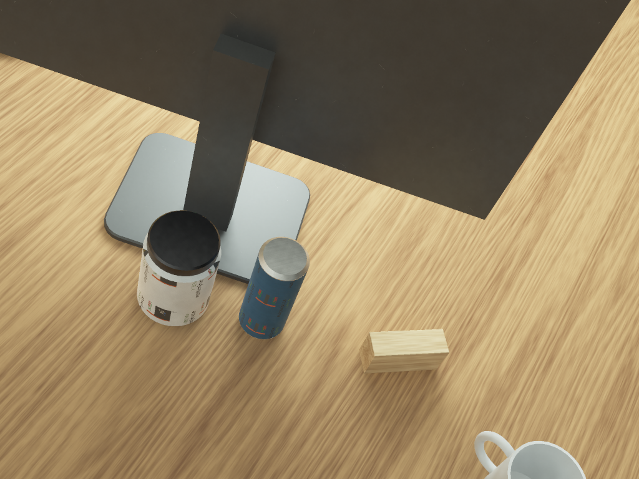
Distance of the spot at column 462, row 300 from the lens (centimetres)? 107.9
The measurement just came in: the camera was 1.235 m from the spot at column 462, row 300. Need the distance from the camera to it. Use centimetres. 123.5
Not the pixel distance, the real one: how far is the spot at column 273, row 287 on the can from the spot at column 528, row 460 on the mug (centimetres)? 37.6
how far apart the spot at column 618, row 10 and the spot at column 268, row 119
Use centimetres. 41.4
